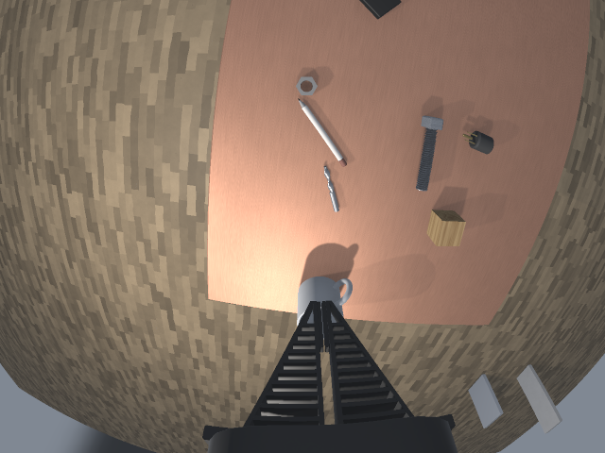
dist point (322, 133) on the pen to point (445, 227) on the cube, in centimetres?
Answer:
23.9
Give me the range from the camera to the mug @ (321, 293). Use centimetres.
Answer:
46.8
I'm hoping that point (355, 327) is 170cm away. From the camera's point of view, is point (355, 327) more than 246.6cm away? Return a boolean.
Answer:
False
